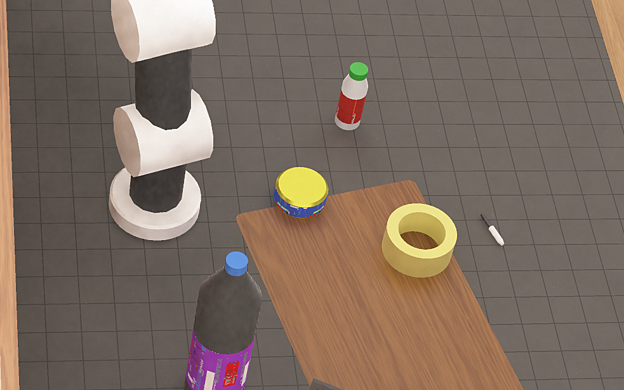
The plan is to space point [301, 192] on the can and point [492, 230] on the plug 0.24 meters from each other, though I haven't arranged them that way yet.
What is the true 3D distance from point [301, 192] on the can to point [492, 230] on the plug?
around 0.32 meters

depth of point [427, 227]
around 3.06 meters

